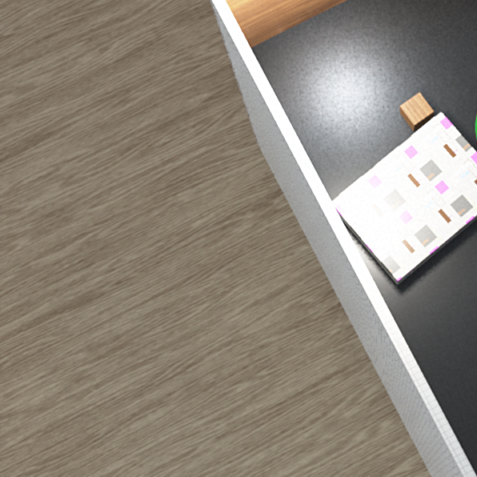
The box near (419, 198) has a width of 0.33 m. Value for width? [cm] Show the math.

True size = 33.0 cm (your figure)
No estimate is needed, so the answer is 33.0 cm.
